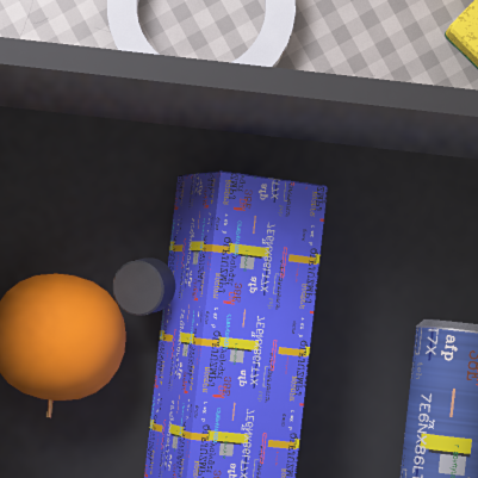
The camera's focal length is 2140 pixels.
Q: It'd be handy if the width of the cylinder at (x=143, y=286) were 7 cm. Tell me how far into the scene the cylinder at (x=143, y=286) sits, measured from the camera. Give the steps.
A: True span ≈ 3.5 cm
Edge pixels: (113, 294), (174, 279)
Span in pixels = √((174 - 113)² + (294 - 279)²) = 63 px
Depth = focal length · true span / span in pixels = 2140 · 3.5 / 63 = 118.9 cm
